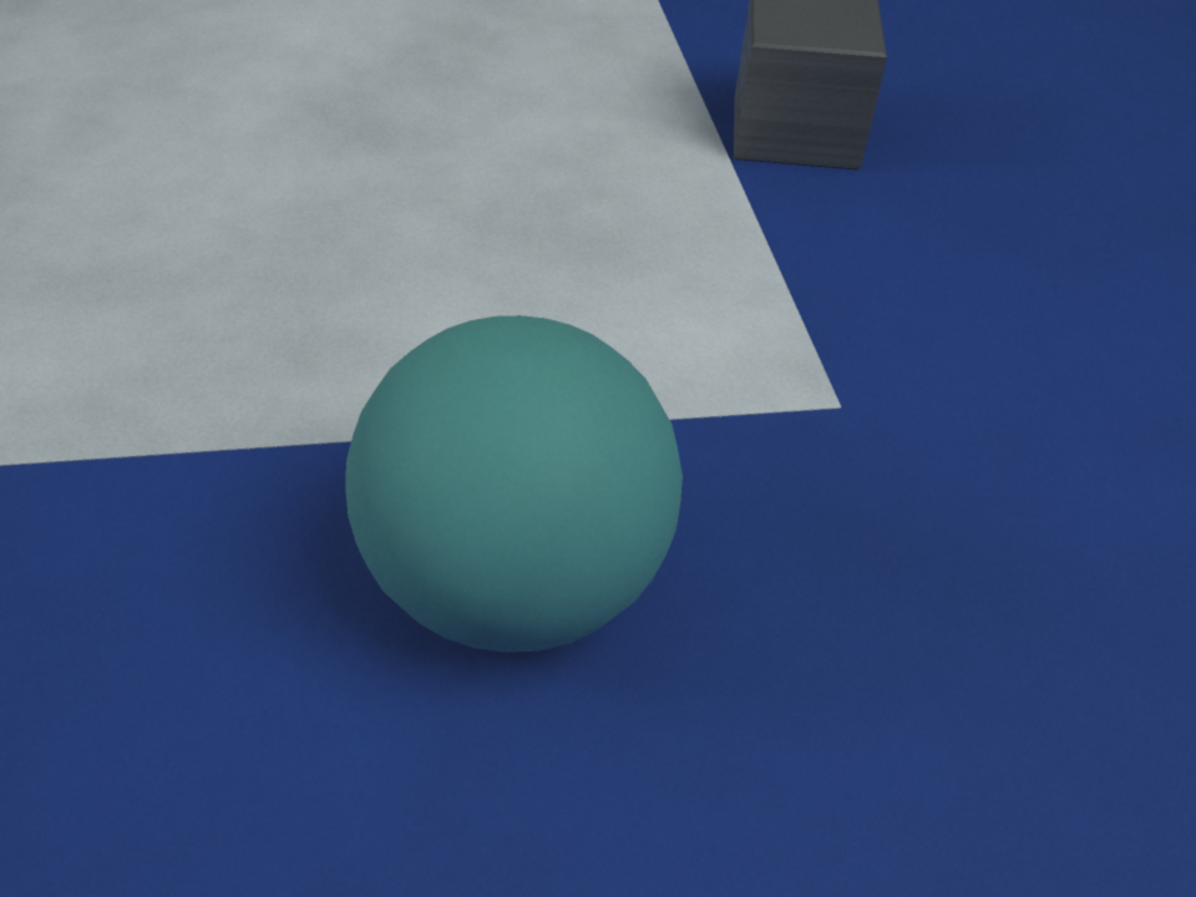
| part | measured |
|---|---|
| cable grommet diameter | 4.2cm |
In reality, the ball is 5.4cm wide.
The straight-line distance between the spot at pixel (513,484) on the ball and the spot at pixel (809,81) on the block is 18.6cm.
